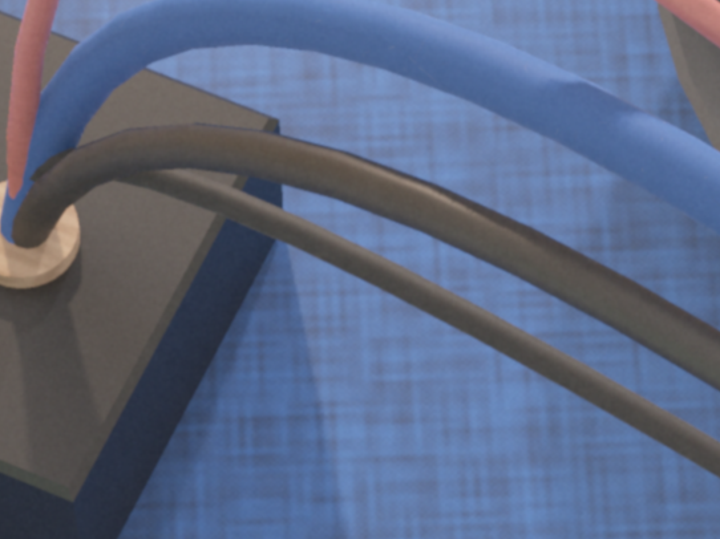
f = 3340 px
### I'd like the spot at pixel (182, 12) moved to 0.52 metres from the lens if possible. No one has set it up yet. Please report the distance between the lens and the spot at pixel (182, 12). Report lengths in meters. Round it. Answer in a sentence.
Its depth is about 0.68 metres.

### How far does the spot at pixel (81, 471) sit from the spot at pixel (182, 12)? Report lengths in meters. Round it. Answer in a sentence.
That's roughly 0.12 metres.

